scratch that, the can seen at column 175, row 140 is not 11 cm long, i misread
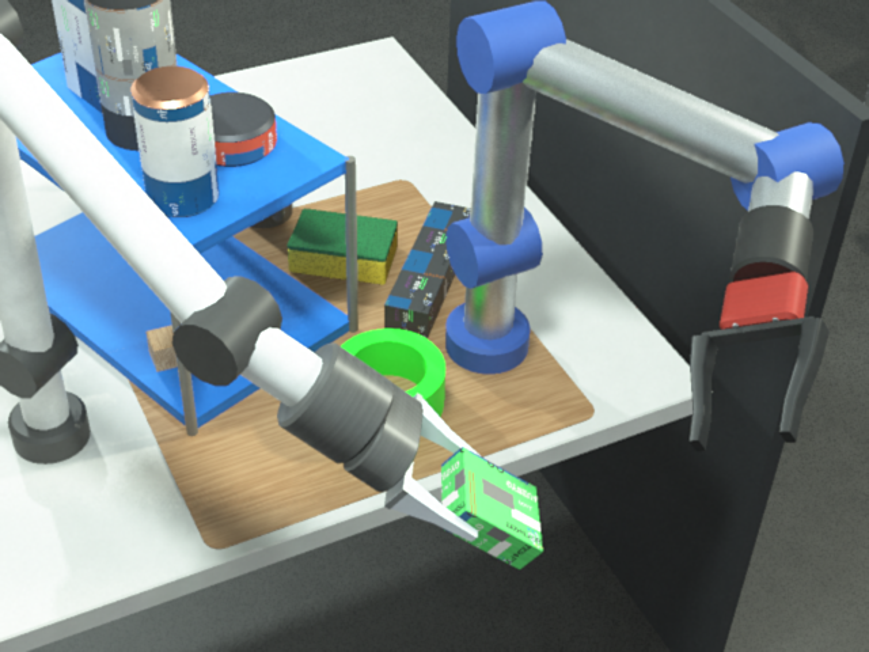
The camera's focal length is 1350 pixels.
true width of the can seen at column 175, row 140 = 6.3 cm
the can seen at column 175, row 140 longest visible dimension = 13.1 cm
